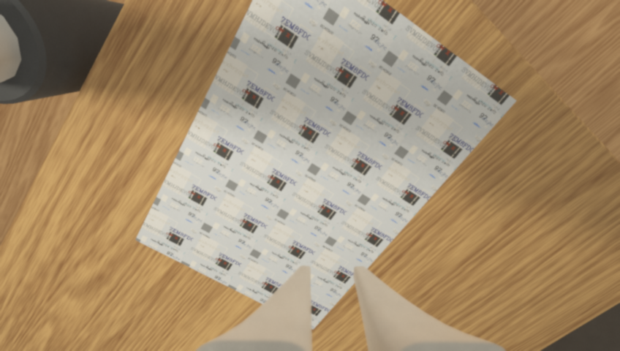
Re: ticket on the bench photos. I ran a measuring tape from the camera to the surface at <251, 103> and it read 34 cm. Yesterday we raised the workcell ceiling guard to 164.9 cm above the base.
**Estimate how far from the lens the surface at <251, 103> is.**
Along the camera's viewing axis, the surface at <251, 103> is 34 cm out.

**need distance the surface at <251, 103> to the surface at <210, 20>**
The straight-line distance between the surface at <251, 103> and the surface at <210, 20> is 8.8 cm.

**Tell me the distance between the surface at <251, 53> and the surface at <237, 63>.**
As the crow flies, the surface at <251, 53> to the surface at <237, 63> is 1.9 cm.

